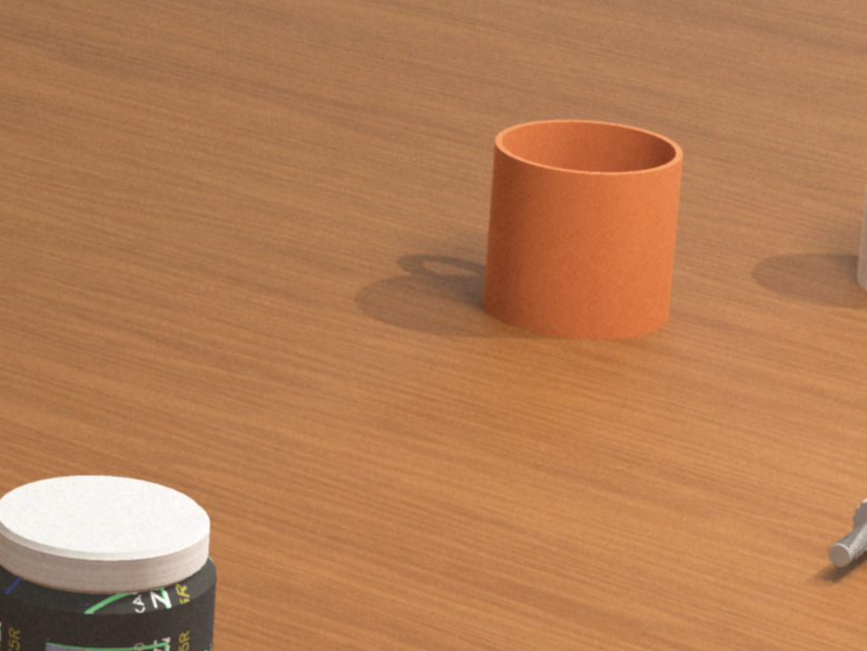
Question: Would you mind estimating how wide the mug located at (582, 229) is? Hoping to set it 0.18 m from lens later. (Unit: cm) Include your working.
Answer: Depth ≈ 204.1 cm
Opposite edges: (489, 222), (674, 237)
Size in pixels = sqrt((674 - 489)^2 + (237 - 222)^2) = 186 px
Focal length ≈ 4360 px
True size = depth * size in pixels / focal length = 204.1 * 186 / 4360 = 8.7 cm
